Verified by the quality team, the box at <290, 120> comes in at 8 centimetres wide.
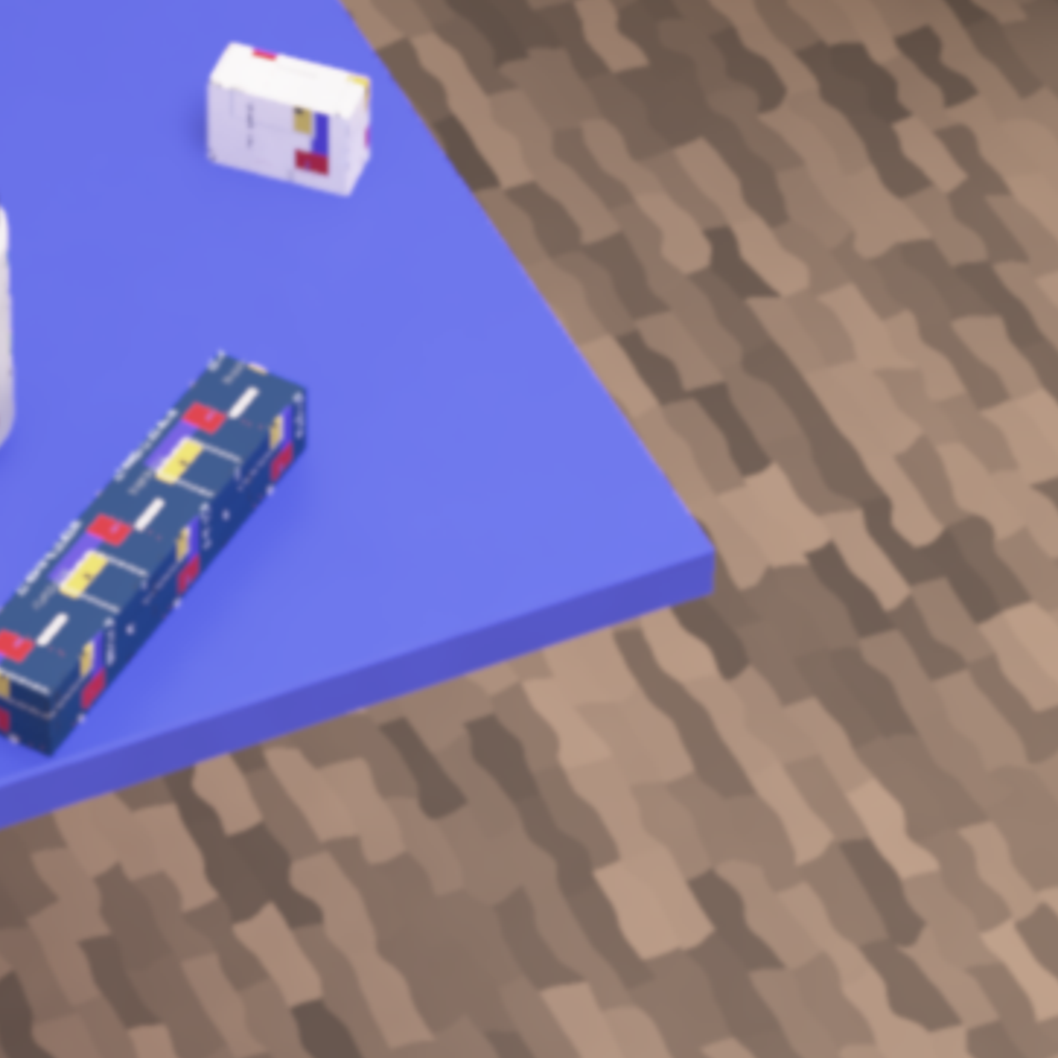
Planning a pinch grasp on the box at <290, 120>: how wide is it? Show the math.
Physical size: about 8.0 cm (from the question)
Answer: 8.0 cm
